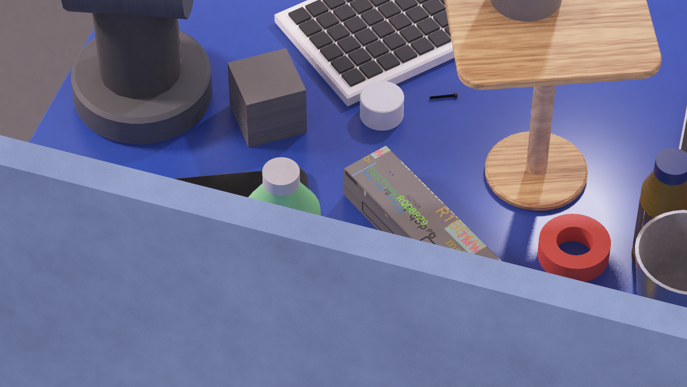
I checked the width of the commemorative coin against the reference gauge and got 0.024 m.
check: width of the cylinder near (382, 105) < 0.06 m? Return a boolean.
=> True
